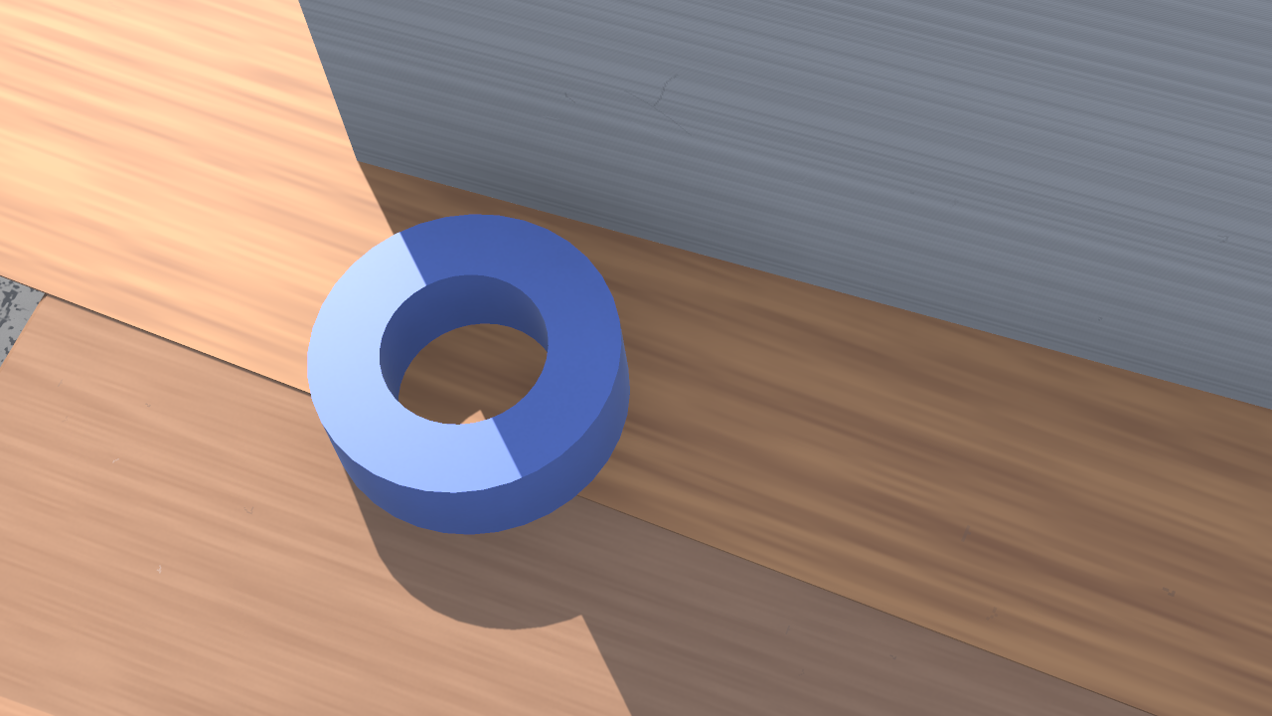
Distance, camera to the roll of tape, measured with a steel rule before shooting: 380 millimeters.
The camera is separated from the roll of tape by 380 millimeters.
